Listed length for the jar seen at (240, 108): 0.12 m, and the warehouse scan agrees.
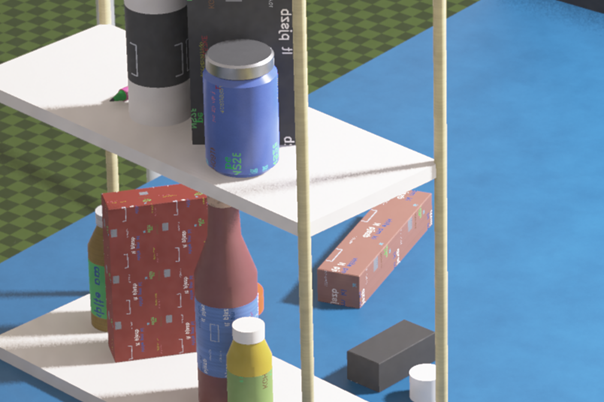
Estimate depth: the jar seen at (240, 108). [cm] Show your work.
Real size = 12.0 cm (from the question)
Edge pixels: (239, 39), (242, 177)
Size in the image = √((242 - 239)² + (177 - 39)²) = 138 px
Focal length ≈ 3900 px
Depth = focal length · real size / size in the image = 3900 · 12.0 / 138 = 339.1 cm
